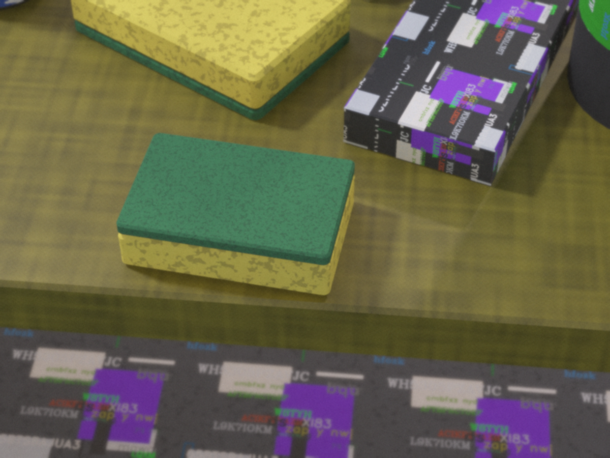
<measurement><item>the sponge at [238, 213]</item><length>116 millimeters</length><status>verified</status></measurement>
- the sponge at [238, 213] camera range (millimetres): 690
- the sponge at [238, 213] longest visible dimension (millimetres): 116
